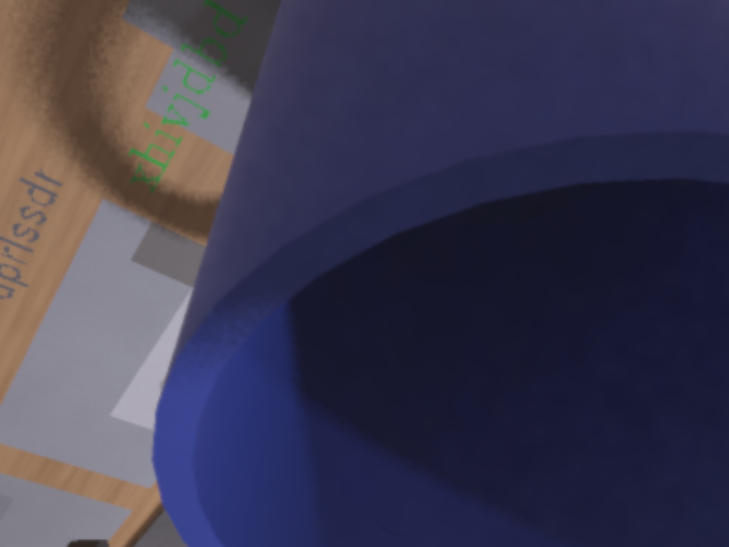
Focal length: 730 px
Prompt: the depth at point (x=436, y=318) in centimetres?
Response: 12.4 cm from the camera.

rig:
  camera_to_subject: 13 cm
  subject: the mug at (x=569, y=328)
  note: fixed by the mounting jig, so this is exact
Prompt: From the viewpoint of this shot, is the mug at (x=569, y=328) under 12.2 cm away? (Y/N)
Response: N

